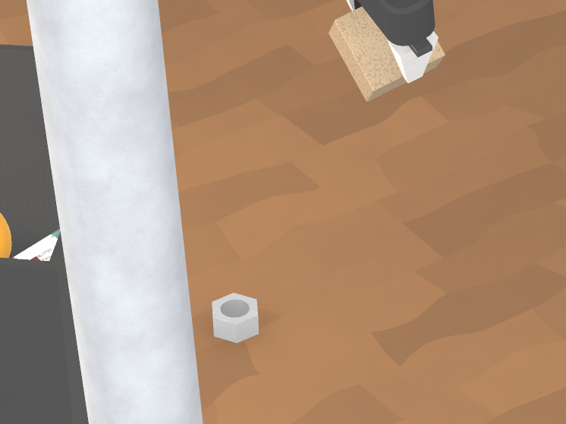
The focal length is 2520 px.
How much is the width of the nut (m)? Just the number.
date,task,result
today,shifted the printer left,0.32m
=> 0.04
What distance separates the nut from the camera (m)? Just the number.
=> 2.14
